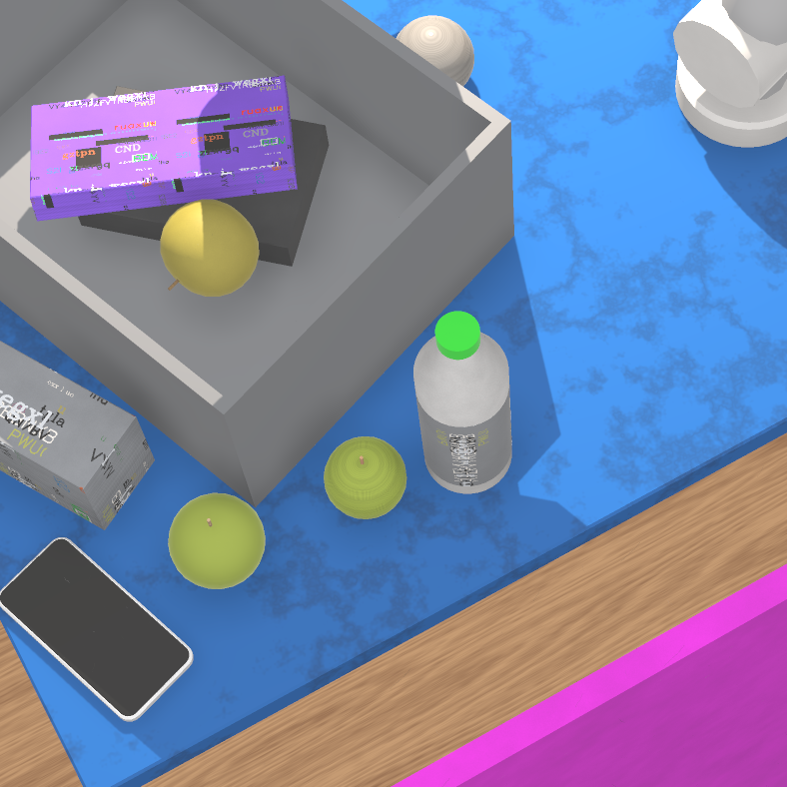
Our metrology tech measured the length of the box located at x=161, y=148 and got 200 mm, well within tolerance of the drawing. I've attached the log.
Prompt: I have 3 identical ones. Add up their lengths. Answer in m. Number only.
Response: 0.6

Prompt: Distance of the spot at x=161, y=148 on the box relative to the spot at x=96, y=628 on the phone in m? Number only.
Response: 0.37

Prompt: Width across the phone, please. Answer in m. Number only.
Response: 0.07

